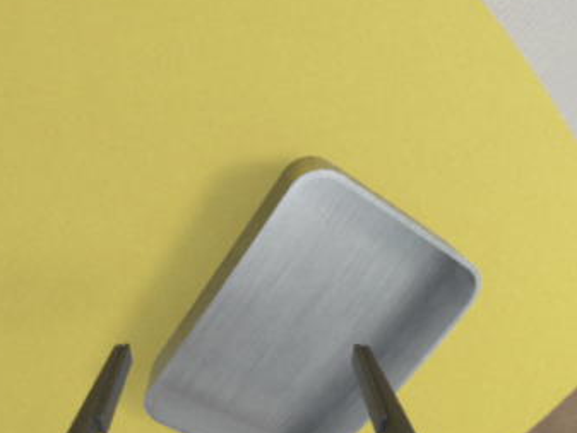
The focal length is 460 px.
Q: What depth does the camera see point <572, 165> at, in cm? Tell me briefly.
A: Around 26.4 centimeters.
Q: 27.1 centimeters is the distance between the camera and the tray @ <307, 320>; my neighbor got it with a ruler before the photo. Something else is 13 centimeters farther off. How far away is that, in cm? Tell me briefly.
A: Going by the figure you gave, it's 40.1 centimeters.
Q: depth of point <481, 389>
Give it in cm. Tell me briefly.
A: The camera is 31.6 centimeters from point <481, 389>.
